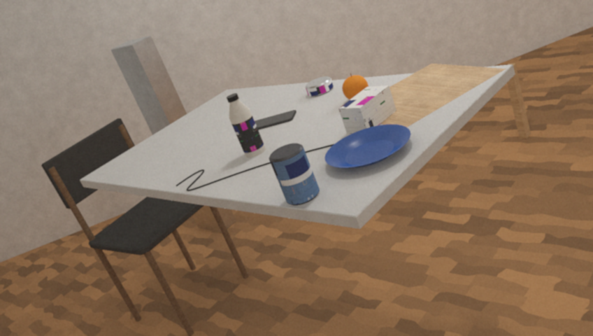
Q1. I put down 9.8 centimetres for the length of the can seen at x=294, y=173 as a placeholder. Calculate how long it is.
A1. 12.5 centimetres

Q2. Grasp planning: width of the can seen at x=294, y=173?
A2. 7.2 centimetres

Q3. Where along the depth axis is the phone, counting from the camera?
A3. 172.9 centimetres

